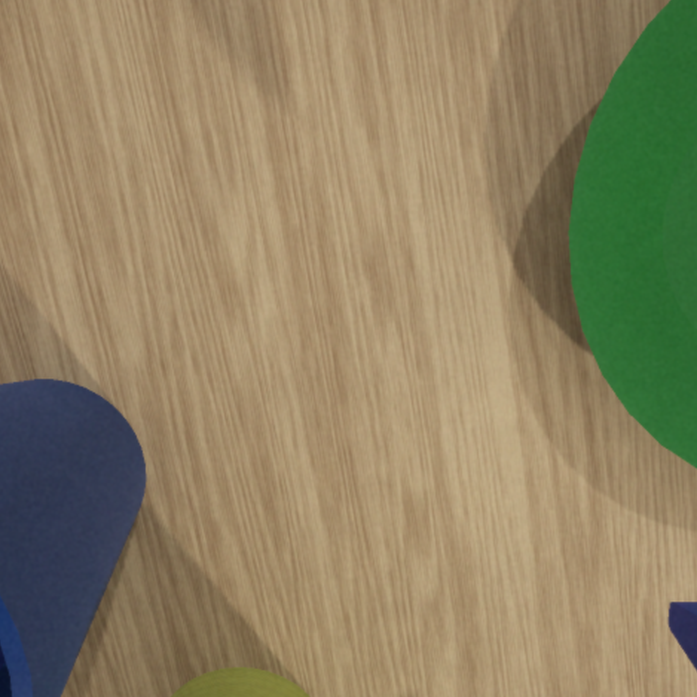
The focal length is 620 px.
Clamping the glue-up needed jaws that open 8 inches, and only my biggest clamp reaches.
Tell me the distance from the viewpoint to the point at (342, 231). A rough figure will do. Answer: Approx. 7 inches
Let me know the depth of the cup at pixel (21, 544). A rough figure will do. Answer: Approx. 4 inches
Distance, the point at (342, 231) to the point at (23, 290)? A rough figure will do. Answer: Approx. 4 inches
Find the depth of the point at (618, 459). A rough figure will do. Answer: Approx. 7 inches
